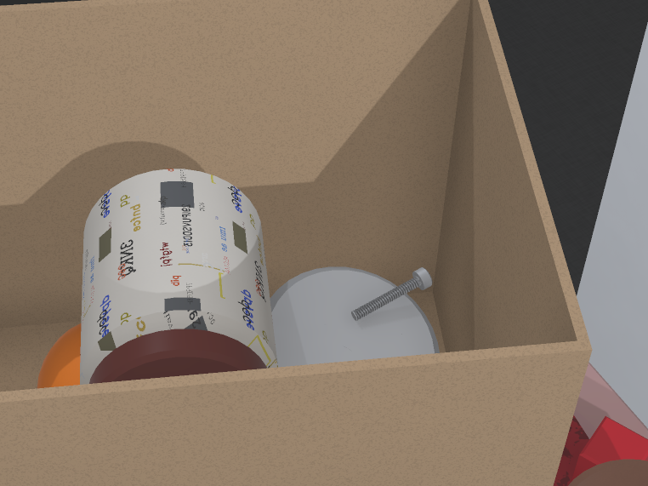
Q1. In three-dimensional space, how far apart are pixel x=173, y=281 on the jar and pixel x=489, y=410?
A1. Around 13.7 cm.

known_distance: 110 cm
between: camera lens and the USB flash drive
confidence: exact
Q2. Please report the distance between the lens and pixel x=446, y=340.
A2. Around 73.9 cm.

